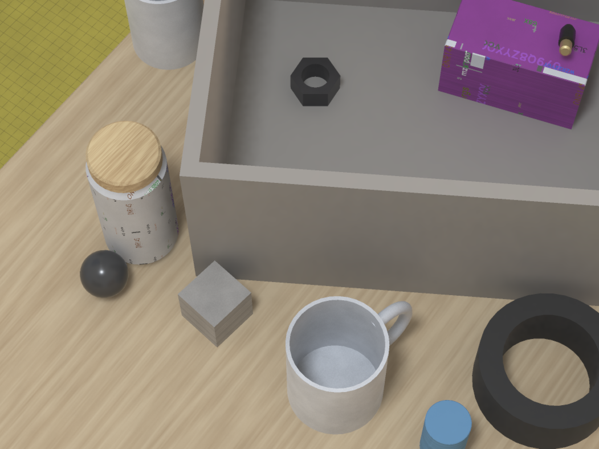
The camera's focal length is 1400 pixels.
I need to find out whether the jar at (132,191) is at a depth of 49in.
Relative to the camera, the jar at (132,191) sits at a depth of 42in.
